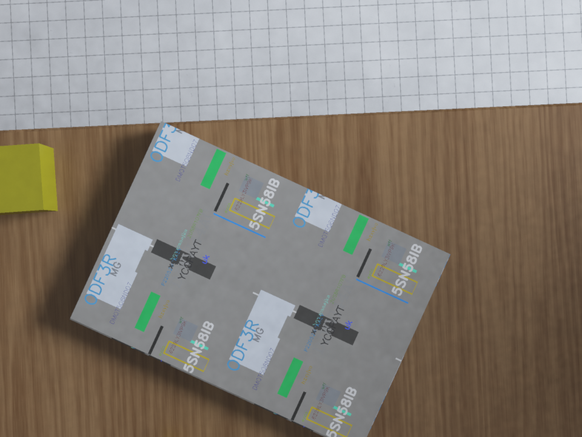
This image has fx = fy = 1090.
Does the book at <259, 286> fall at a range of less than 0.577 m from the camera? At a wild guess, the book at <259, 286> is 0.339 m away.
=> no
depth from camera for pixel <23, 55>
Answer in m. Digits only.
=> 1.374
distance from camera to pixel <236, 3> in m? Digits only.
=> 1.374
